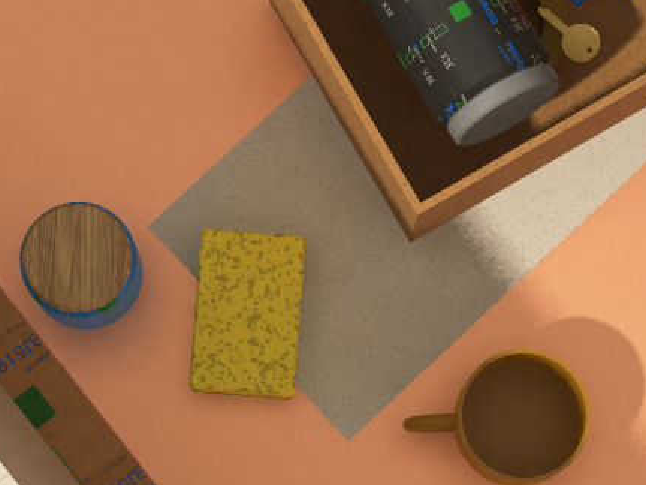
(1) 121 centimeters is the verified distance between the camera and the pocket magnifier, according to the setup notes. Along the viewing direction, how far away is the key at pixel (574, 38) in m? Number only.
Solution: 2.6
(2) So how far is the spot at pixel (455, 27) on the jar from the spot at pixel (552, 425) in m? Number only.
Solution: 0.31
